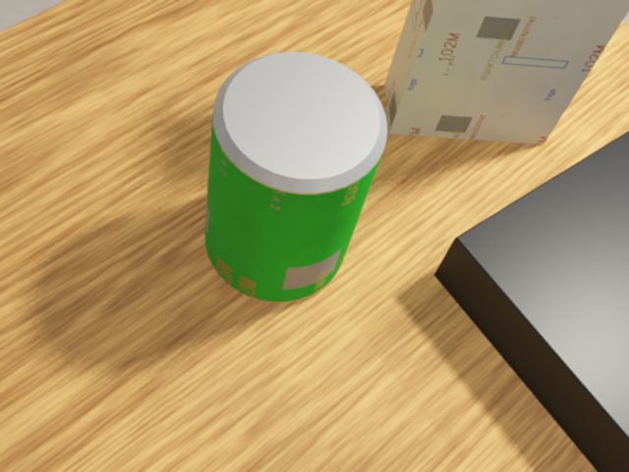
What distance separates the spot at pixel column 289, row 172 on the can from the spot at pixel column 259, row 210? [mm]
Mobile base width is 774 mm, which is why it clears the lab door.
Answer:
That's roughly 27 mm.
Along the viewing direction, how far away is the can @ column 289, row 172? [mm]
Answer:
I'd estimate 340 mm.
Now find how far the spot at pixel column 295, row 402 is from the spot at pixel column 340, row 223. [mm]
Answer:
approx 93 mm
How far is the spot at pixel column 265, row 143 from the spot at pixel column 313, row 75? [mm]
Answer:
I get 43 mm.
